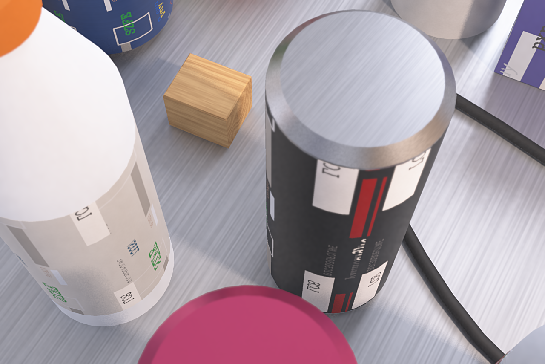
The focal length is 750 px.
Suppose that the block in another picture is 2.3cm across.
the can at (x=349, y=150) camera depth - 19.5cm.
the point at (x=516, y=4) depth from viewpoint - 38.9cm.
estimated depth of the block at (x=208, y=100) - 33.1cm.
